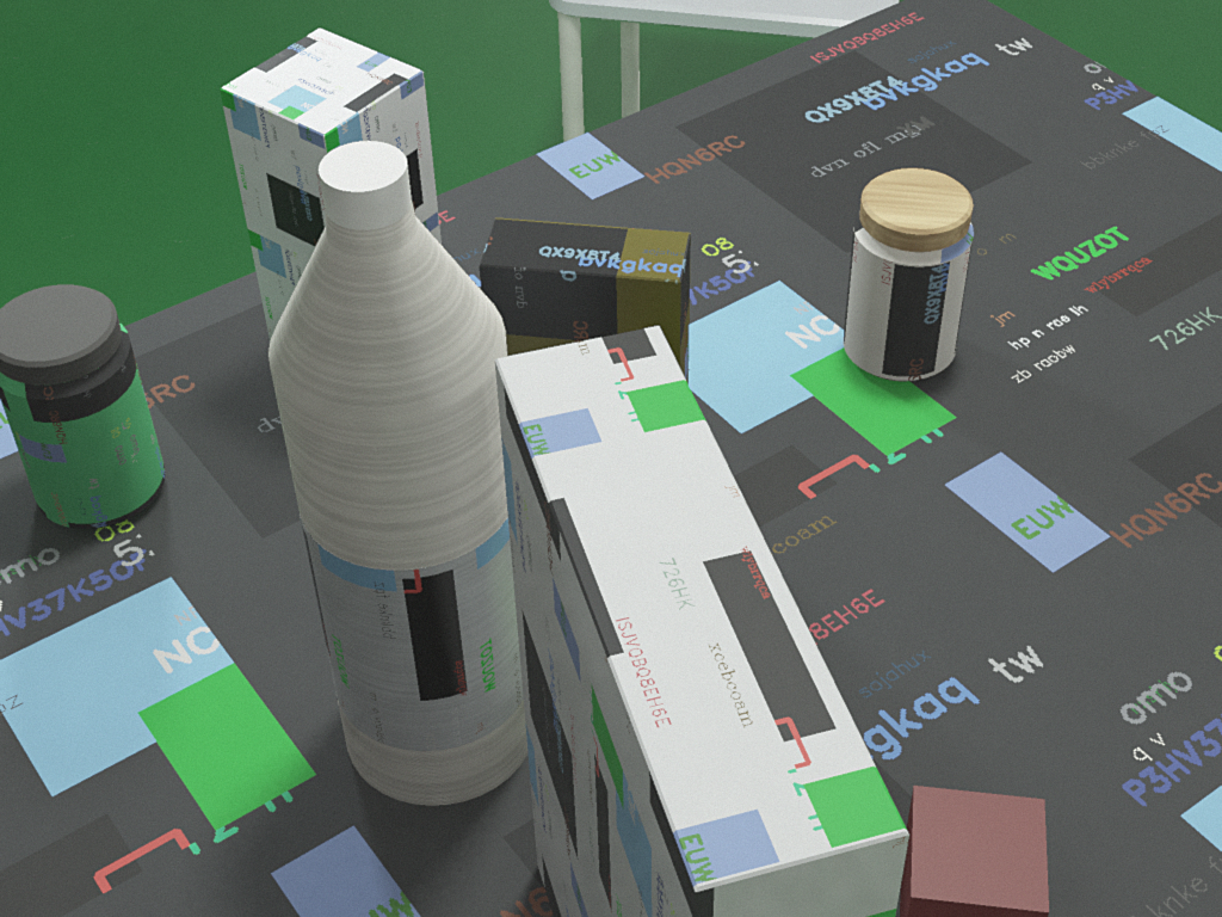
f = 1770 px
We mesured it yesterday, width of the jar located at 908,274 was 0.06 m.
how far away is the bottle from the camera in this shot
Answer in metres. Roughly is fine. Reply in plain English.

The distance between the lens and the bottle is 0.63 m.

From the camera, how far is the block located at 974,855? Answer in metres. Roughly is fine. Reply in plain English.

The depth of the block located at 974,855 is 0.68 m.

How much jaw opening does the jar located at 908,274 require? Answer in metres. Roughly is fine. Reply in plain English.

The jar located at 908,274 has a width of 0.06 m.

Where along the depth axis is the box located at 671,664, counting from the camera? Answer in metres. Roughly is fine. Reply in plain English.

The scene depth at the box located at 671,664 is 0.46 m.

